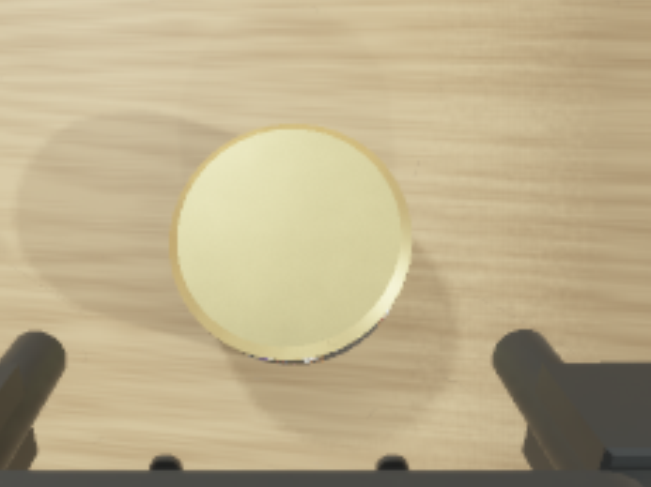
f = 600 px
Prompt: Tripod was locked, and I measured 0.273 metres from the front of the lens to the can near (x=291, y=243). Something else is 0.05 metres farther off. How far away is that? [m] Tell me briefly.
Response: It works out to 0.323 metres.

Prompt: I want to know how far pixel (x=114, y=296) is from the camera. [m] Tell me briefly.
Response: It's 0.316 metres away.

